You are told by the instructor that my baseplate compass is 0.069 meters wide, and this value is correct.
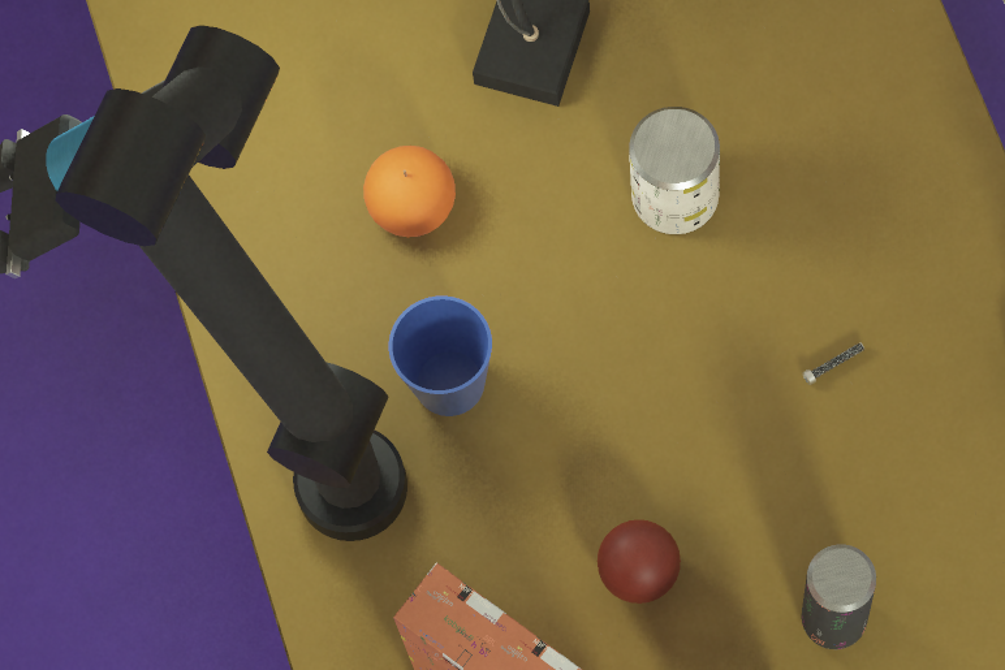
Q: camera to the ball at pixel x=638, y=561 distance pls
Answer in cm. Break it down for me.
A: True span ~ 6.5 cm
Edges: (609, 590), (667, 533)
Span in the image = sqrt((667 - 609)**2 + (590 - 533)**2) = 81 px
Focal length ~ 2990 px
Distance = focal length * true span / span in the image = 2990 * 6.5 / 81 = 239.9 cm
